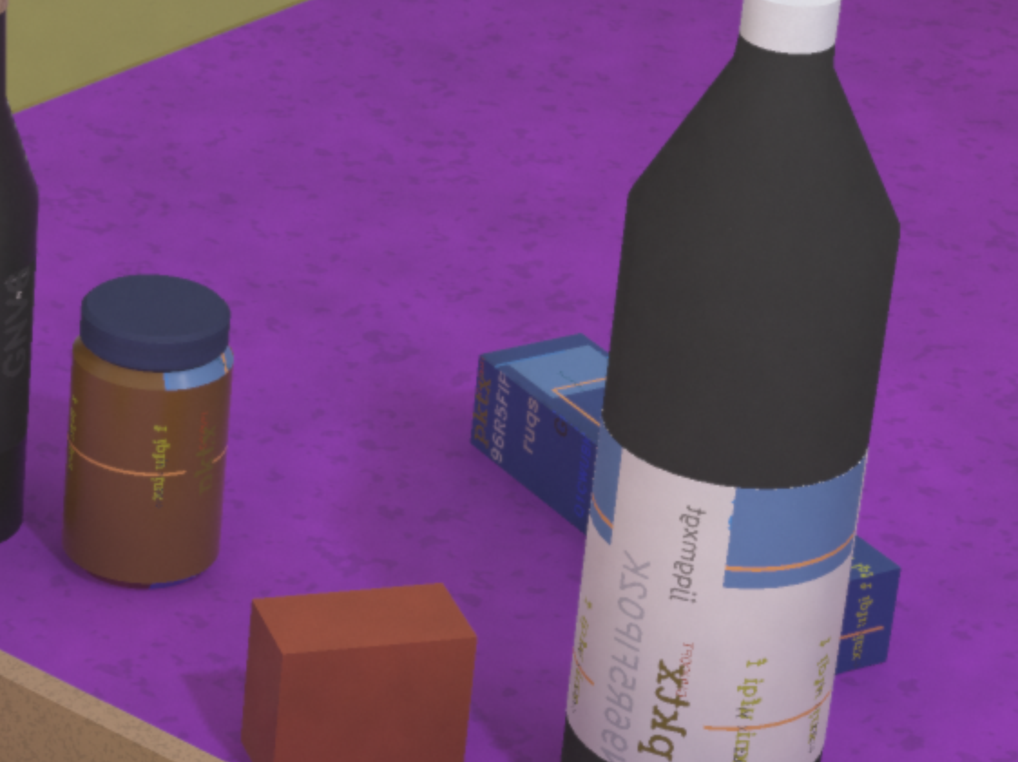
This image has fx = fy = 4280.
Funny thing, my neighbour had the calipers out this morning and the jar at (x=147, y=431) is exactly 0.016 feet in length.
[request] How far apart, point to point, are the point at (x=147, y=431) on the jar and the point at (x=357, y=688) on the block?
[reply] 0.5 feet
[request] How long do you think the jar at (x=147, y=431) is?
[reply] It looks closer to 0.4 feet, so I'd double-check that 0.016 feet.
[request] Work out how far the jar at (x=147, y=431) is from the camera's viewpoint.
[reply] 5.2 feet
